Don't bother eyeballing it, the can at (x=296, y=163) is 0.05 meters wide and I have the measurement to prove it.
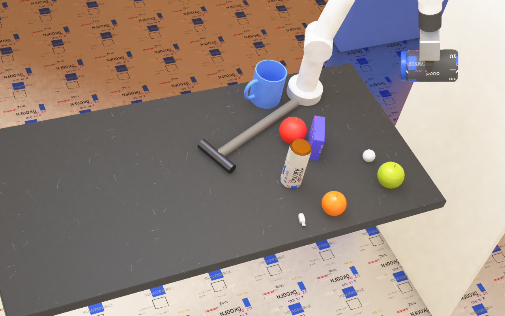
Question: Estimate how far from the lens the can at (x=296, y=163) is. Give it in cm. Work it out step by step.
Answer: True span ≈ 5.0 cm (your figure)
Edge pixels: (285, 160), (305, 166)
Span in the image = sqrt((305 - 285)^2 + (166 - 160)^2) = 21 px
Focal length ≈ 820 px
Distance = focal length * true span / span in the image = 820 * 5.0 / 21 = 195.2 cm
